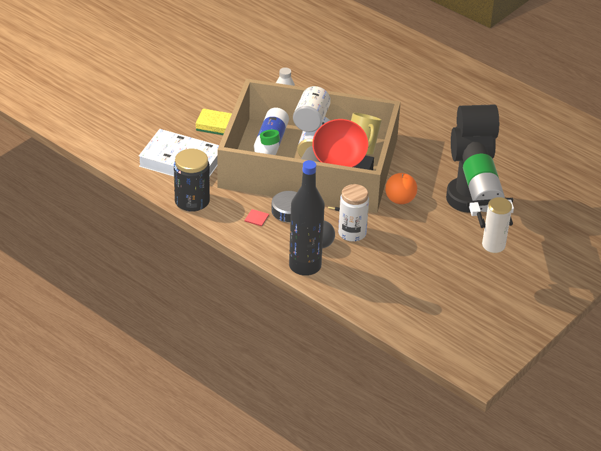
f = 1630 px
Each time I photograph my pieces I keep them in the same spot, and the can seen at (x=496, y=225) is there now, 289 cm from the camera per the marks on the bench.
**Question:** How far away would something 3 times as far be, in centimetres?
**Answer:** 867 cm.

